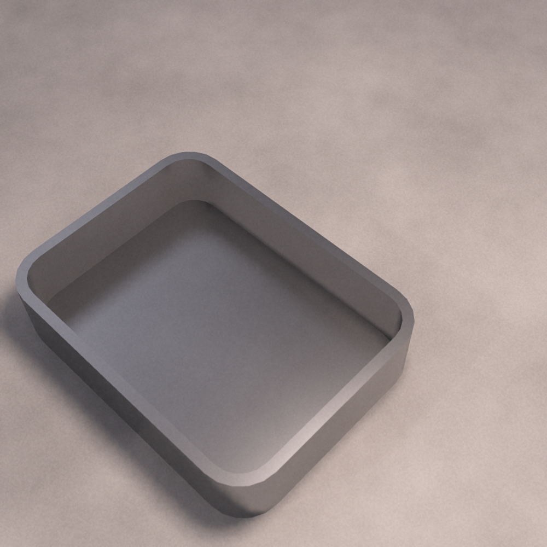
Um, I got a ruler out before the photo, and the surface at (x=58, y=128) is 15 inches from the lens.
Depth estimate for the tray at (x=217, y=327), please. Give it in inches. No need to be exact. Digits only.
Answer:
12
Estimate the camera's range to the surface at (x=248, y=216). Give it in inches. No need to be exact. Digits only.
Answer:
13
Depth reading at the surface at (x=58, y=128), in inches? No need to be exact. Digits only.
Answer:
15
